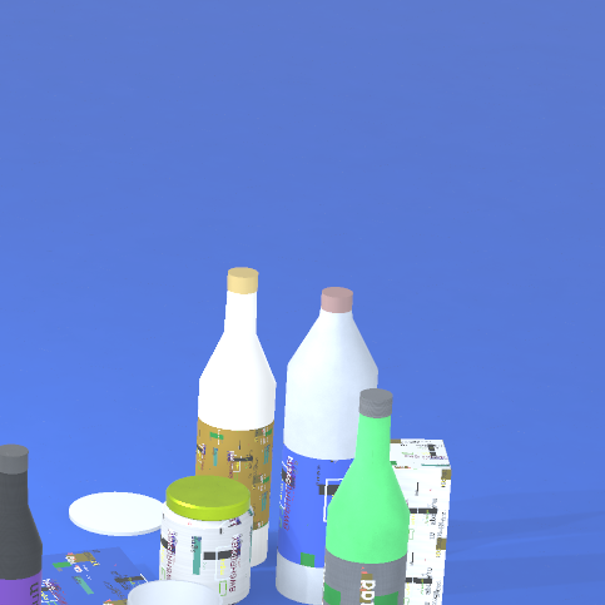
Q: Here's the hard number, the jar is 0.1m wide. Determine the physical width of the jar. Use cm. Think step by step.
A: Real size = 10.0 cm (given)
So the width is 10.0 cm.
